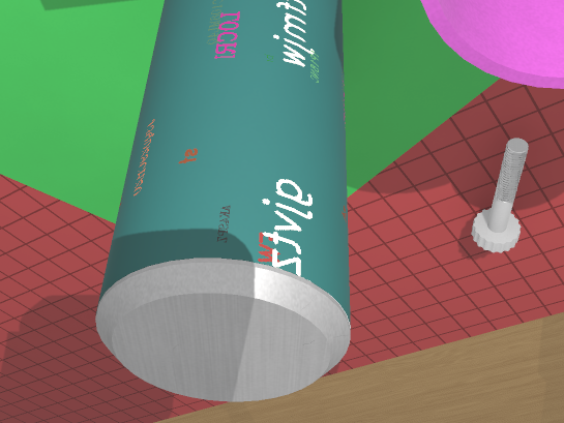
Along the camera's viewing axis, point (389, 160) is 31 cm out.
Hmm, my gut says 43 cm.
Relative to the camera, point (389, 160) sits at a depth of 31 cm.
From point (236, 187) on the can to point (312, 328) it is 3 cm.
